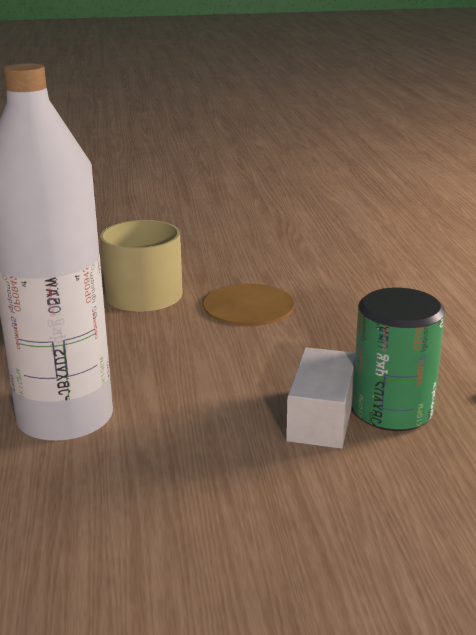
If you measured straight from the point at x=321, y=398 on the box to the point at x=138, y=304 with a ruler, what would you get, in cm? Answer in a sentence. In the real scene, the point at x=321, y=398 on the box and the point at x=138, y=304 are separated by 32.4 cm, point to point.
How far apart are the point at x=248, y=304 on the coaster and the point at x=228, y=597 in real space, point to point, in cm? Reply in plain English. Straight-line distance, the point at x=248, y=304 on the coaster to the point at x=228, y=597: 44.9 cm.
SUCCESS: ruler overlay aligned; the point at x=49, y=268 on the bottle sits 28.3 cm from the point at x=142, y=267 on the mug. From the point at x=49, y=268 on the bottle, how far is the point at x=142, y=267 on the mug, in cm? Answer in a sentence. The 3D distance between the point at x=49, y=268 on the bottle and the point at x=142, y=267 on the mug comes to 28.3 cm.
